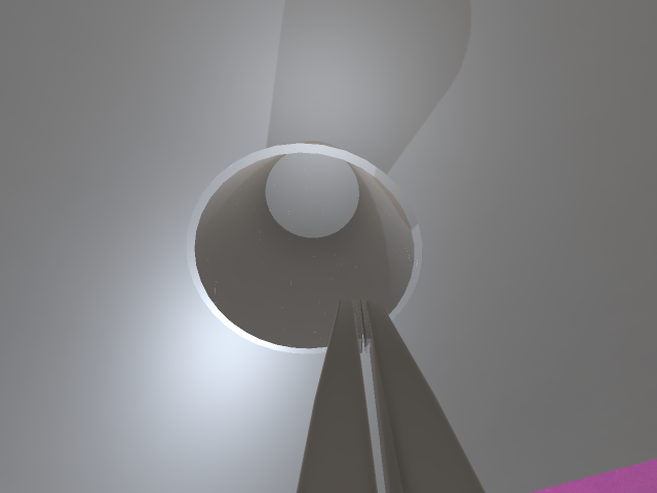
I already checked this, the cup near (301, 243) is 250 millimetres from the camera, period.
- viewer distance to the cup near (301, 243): 250 millimetres
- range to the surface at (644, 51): 214 millimetres
